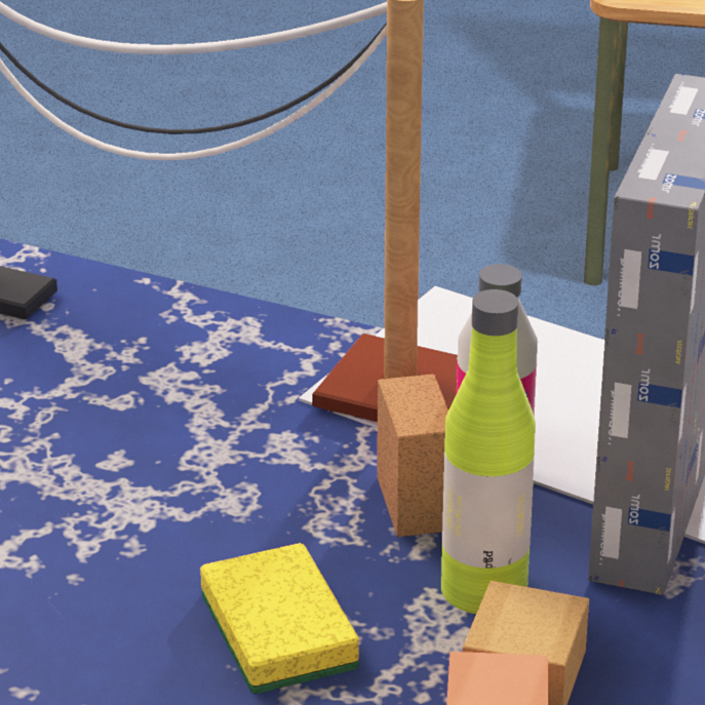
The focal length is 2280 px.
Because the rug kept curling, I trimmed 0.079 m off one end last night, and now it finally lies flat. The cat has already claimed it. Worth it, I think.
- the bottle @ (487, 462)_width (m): 0.06
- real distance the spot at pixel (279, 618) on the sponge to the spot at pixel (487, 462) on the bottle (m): 0.17
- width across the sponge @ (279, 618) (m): 0.08
